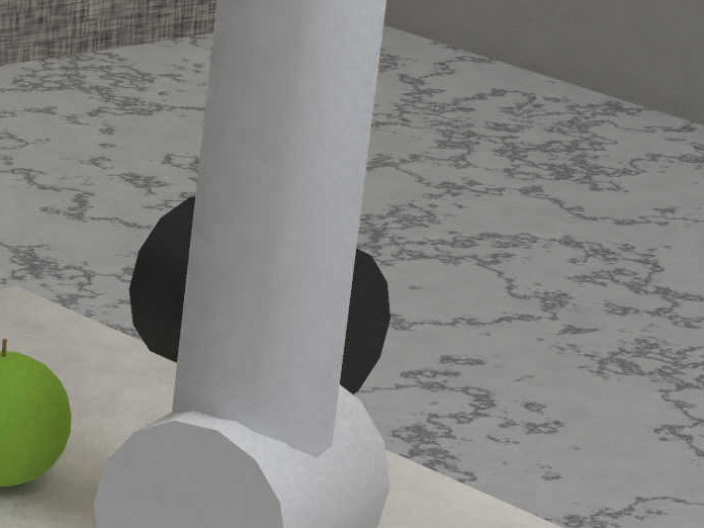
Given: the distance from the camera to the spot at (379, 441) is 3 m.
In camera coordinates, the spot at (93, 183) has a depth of 7.93 m.
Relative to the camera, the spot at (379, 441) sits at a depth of 3 m.
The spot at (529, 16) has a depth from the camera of 8.97 m.
